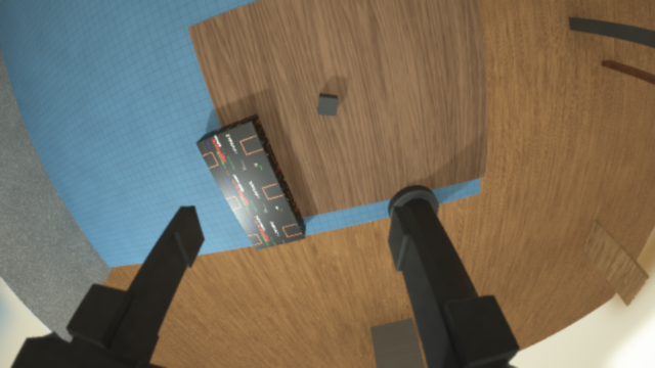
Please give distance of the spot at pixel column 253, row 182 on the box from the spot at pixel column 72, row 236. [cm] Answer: 52.7 cm
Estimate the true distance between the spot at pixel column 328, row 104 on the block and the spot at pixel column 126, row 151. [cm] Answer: 36.7 cm
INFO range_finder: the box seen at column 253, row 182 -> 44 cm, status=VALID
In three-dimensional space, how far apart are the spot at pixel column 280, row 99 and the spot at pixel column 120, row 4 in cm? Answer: 34.6 cm
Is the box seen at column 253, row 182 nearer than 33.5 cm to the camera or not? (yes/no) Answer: no
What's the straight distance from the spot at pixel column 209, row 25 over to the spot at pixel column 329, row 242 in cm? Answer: 163.8 cm
